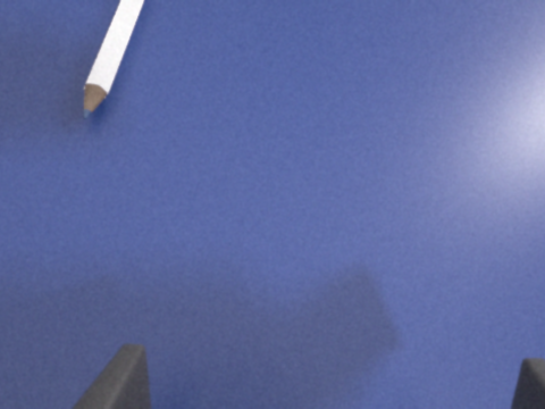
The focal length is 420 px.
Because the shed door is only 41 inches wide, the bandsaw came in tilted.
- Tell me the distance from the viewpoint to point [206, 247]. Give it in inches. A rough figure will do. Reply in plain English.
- 6 inches from the camera.
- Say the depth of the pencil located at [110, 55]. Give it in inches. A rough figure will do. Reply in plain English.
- The camera is 7 inches from the pencil located at [110, 55].
